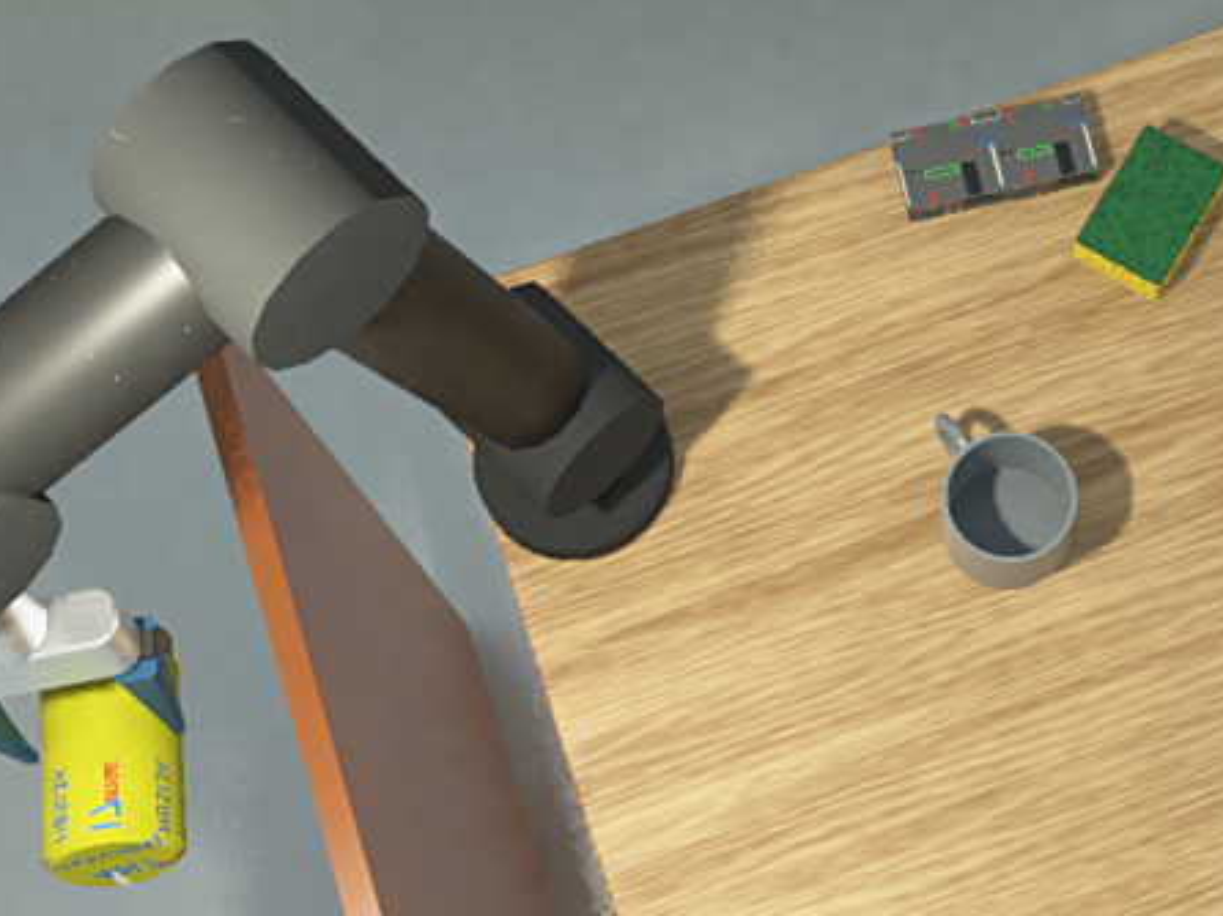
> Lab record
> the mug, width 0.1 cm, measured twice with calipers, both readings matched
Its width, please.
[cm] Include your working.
0.1 cm can't be right, so I'll go by the picture.
Depth ~ 169.8 cm
Opposite edges: (944, 505), (1075, 493)
Span in pixels = sqrt((1075 - 944)**2 + (505 - 493)**2) = 132 px
Focal length ~ 2530 px
Real span = depth * span in pixels / focal length = 169.8 * 132 / 2530 = 8.9 cm
